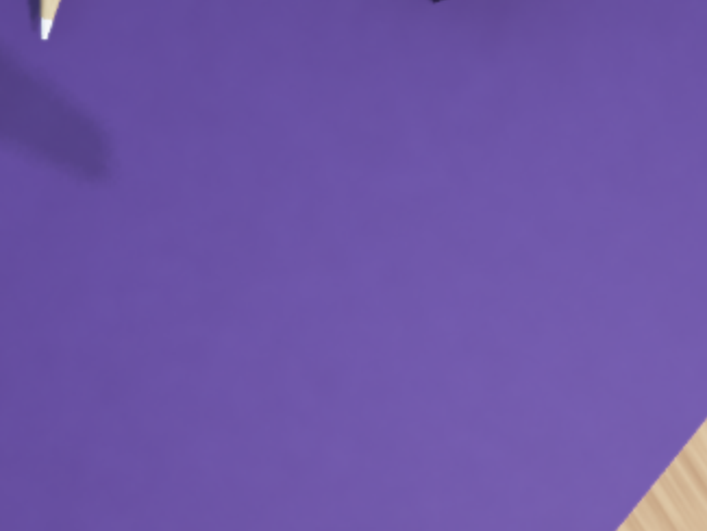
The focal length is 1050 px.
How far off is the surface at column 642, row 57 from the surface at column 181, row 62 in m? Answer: 0.127
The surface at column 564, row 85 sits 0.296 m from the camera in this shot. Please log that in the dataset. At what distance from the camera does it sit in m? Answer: 0.296
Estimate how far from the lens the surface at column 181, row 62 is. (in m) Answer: 0.284
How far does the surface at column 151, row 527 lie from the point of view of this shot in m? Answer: 0.305
